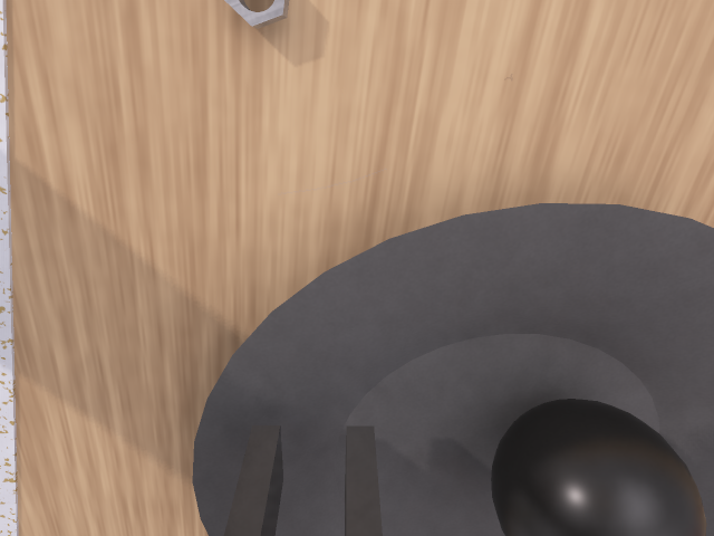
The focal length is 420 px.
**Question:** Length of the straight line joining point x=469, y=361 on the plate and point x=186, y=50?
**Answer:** About 8.8 centimeters.

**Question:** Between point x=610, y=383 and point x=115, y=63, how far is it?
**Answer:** About 12.8 centimeters.

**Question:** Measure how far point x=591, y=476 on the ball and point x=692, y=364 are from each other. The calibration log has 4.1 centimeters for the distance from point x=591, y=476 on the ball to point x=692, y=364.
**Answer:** 4.1 centimeters.

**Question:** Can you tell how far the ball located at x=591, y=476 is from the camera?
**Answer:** About 7.8 centimeters.

